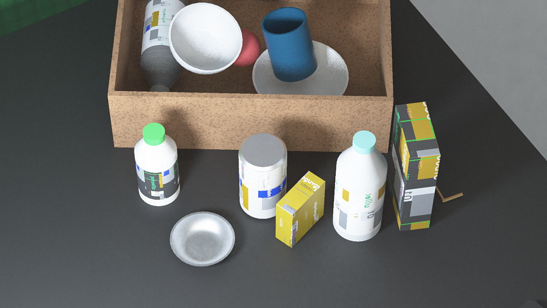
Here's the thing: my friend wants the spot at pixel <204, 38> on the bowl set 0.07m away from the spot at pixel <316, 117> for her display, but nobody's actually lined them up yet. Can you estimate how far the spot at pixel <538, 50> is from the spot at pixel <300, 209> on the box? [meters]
1.29m.
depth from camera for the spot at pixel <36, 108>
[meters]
2.21m.
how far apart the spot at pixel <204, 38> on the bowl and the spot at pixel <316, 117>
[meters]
0.23m.
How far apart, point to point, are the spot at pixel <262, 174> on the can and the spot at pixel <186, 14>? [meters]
0.32m.
